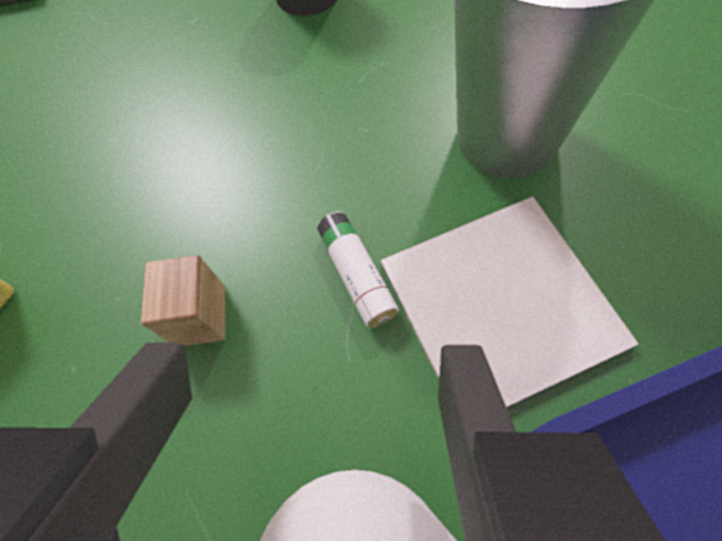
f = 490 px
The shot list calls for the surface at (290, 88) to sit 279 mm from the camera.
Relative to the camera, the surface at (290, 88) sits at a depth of 258 mm.
